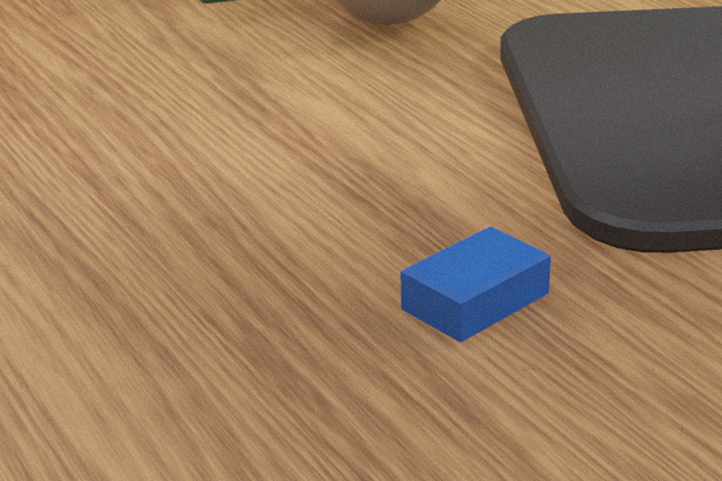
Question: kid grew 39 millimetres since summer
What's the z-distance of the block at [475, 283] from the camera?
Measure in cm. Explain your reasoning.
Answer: True size ≈ 3.8 cm
Opposite edges: (413, 315), (542, 250)
Size in the image = sqrt((542 - 413)^2 + (315 - 250)^2) = 144 px
Focal length ≈ 1370 px
Depth = focal length * true size / size in the image = 1370 * 3.8 / 144 = 36.2 cm
